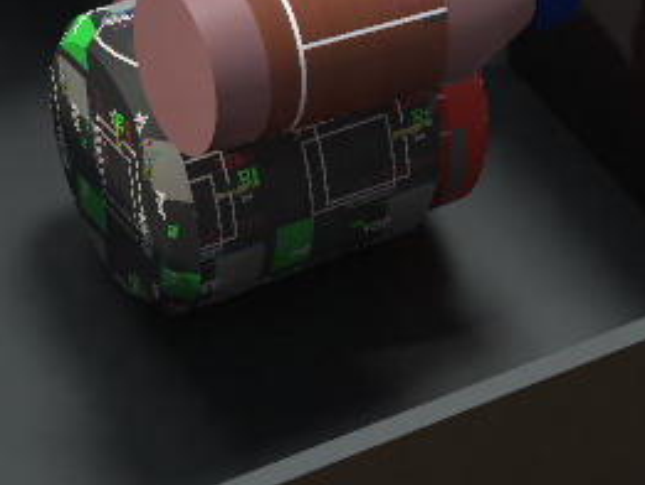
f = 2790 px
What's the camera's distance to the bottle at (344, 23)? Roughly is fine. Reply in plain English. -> Looks like 68 cm.
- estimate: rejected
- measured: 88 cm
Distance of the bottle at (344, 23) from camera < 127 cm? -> yes
